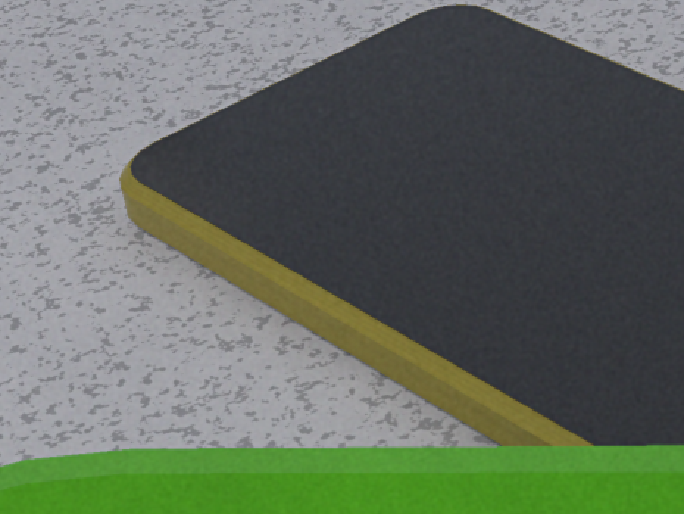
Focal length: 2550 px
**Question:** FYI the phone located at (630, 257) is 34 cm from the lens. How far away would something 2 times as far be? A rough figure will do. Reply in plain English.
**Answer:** Going by the figure you gave, it's 68 cm.

